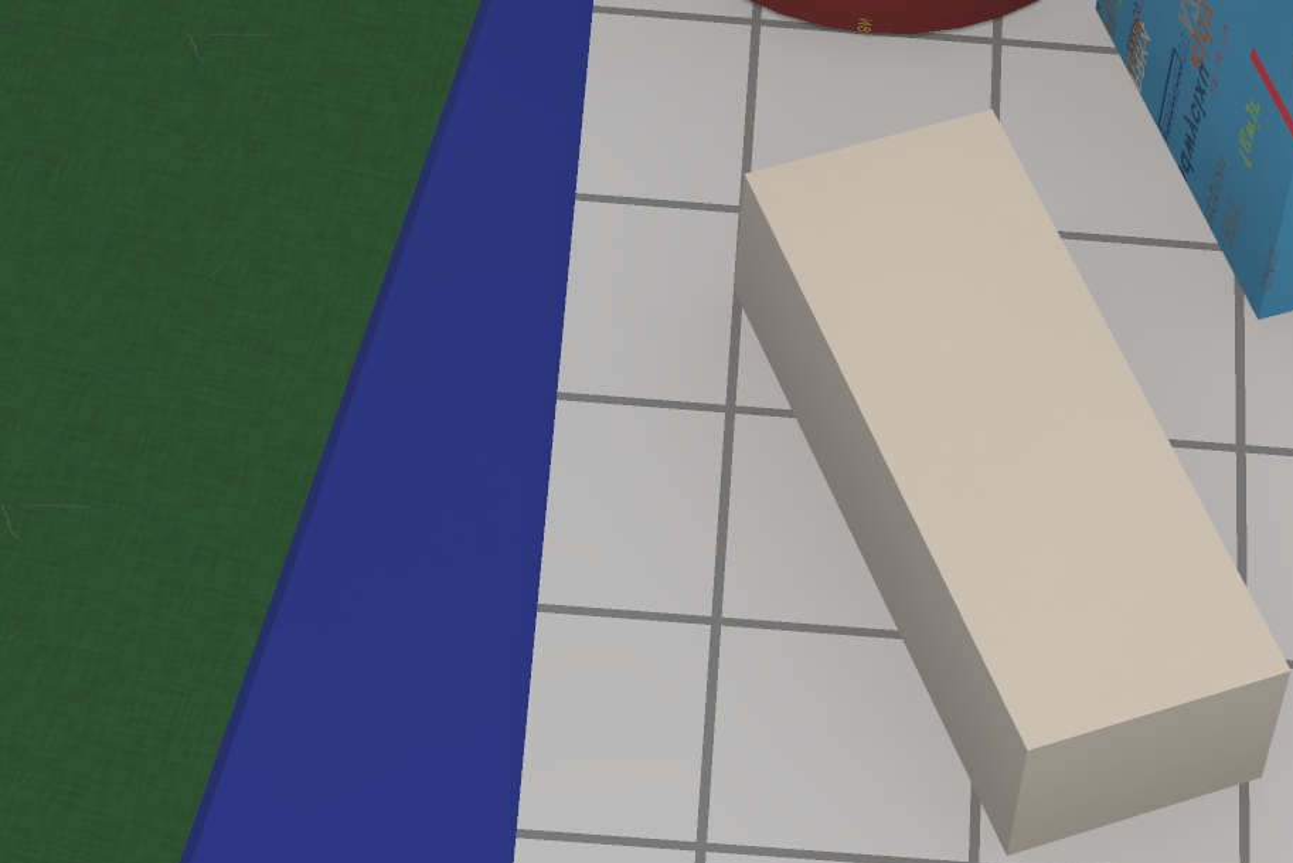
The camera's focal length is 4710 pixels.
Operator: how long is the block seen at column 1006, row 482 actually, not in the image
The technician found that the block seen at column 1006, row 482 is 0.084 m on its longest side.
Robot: 0.084 m.
